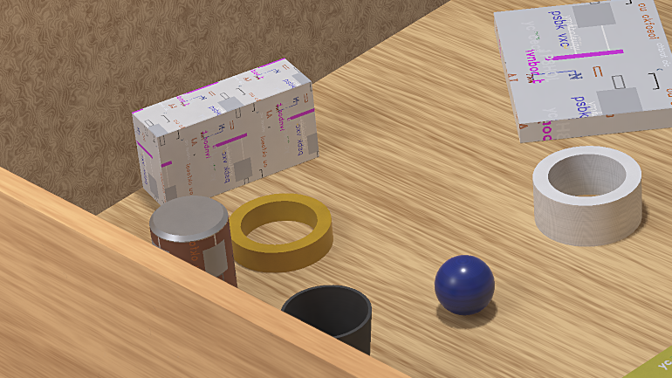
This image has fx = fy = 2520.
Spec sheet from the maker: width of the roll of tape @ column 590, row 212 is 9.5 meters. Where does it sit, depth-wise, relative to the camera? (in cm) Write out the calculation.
9.5 meters can't be right, so I'll go by the picture.
Real size ≈ 10.3 cm
Opposite edges: (533, 197), (640, 194)
Apparent size = sqrt((640 - 533)^2 + (197 - 194)^2) = 107 px
Depth = focal length * real size / apparent size = 2520 * 10.3 / 107 = 242.6 cm
